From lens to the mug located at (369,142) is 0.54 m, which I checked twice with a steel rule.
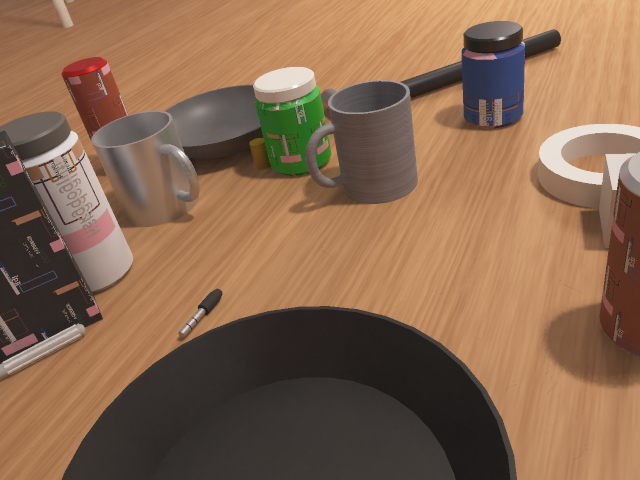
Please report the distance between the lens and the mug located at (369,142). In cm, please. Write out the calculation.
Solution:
Distance from the camera ≈ 54.0 cm (your figure)
There's nothing to calculate: the depth is 54.0 cm.
